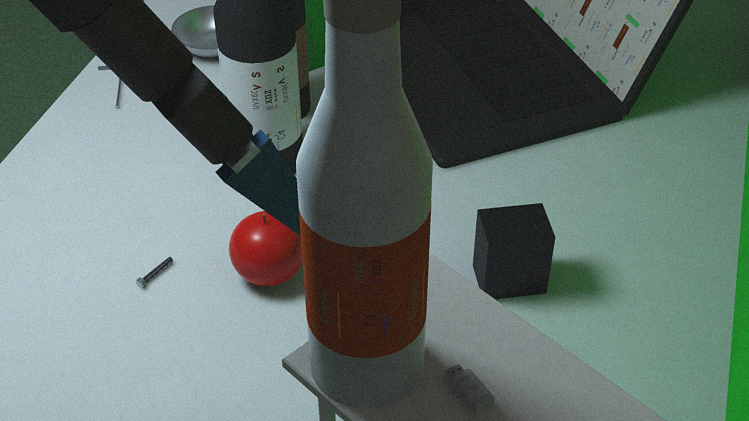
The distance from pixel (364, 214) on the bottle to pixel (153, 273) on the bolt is 59 centimetres.
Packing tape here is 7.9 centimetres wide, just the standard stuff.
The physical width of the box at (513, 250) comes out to 8 centimetres.
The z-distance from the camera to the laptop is 122 centimetres.
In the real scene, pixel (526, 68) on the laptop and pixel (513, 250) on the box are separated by 36 centimetres, point to point.
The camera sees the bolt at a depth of 99 centimetres.
